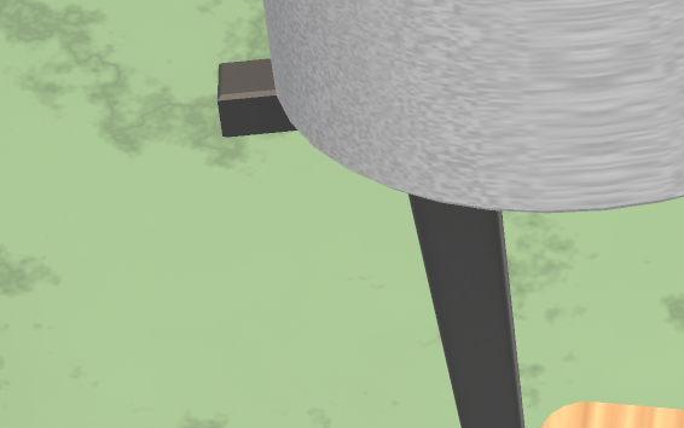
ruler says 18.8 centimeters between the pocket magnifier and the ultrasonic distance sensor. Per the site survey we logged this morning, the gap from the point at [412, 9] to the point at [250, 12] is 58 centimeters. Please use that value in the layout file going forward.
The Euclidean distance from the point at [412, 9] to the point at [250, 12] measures 58 centimeters.
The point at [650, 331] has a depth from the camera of 92.5 centimeters.
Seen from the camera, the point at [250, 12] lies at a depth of 99.7 centimeters.
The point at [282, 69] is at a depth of 44.2 centimeters.
